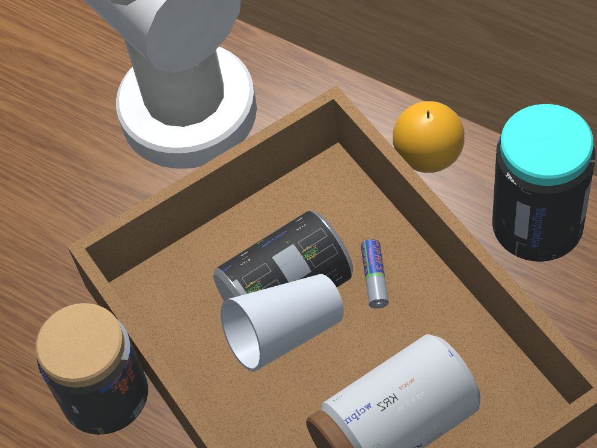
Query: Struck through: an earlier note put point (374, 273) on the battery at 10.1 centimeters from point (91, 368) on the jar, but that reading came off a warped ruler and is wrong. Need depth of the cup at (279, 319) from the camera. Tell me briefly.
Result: Maybe 115.2 centimeters.
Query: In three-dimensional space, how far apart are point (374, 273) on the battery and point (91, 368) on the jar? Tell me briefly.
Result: I get 28.4 centimeters.
